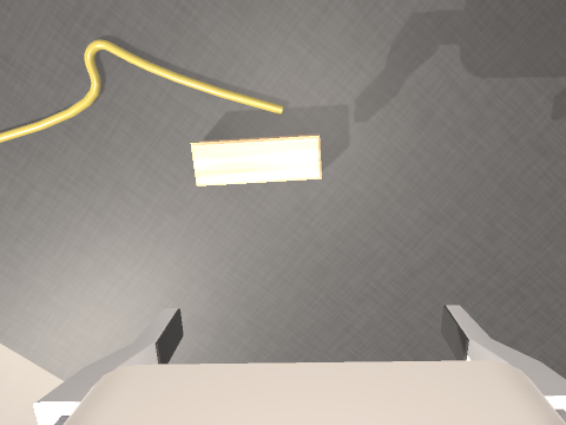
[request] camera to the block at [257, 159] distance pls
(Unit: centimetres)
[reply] 19.6 cm
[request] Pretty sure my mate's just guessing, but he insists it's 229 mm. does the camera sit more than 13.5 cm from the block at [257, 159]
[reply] yes
